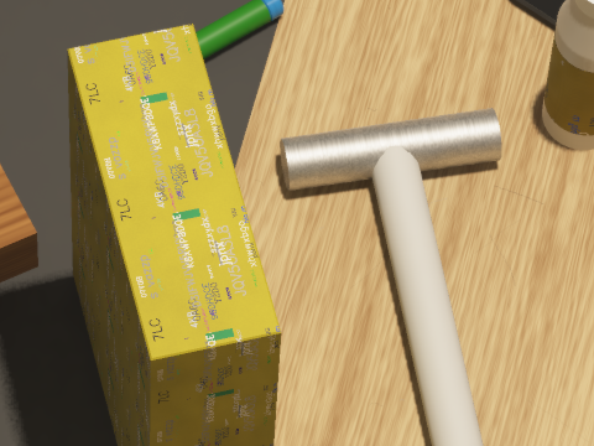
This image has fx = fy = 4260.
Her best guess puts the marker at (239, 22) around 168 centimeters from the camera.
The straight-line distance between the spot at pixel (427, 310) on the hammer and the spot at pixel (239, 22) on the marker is 20 centimeters.
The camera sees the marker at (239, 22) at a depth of 221 centimeters.
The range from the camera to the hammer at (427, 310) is 212 centimeters.
